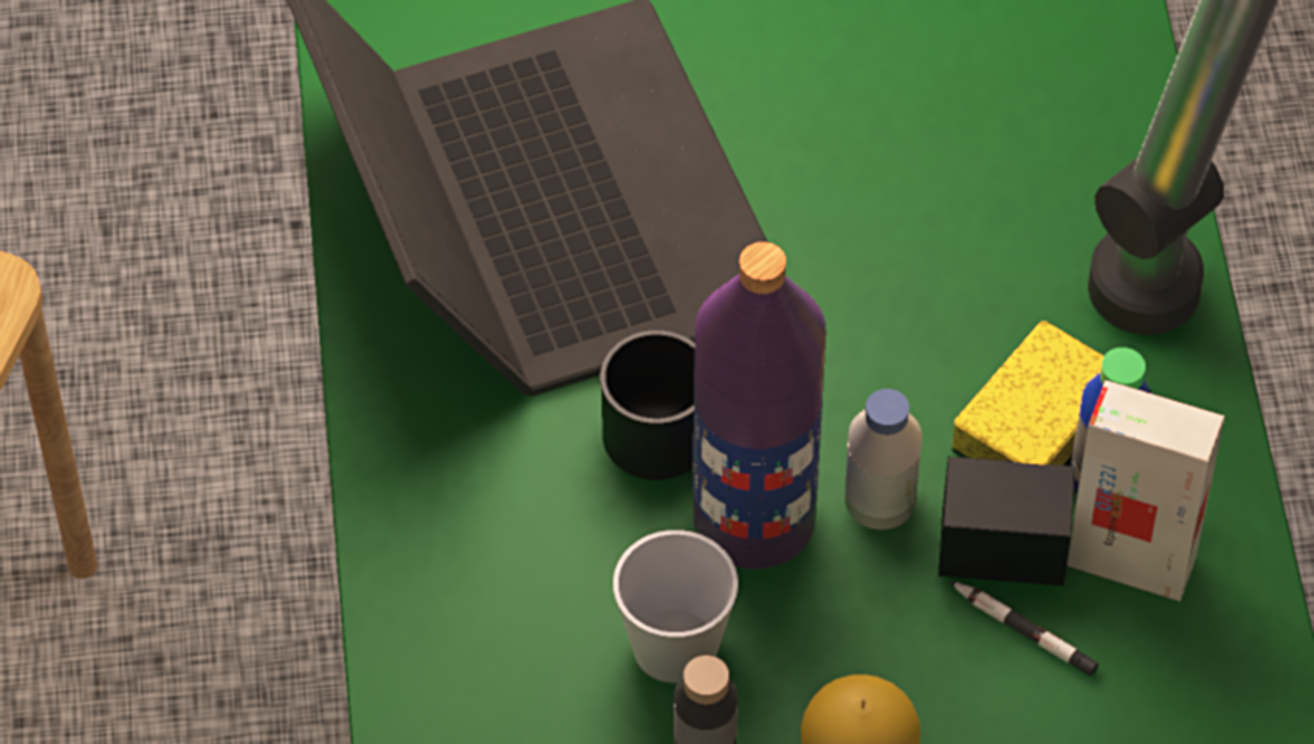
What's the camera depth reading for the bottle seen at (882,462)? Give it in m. Roughly 2.84 m from the viewpoint.
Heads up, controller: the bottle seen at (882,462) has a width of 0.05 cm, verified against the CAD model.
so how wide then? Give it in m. It looks closer to 0.05 m, so I'd double-check that 0.05 cm.
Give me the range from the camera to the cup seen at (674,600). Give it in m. Depth: 2.86 m.
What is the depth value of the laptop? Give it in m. The camera is 3.07 m from the laptop.
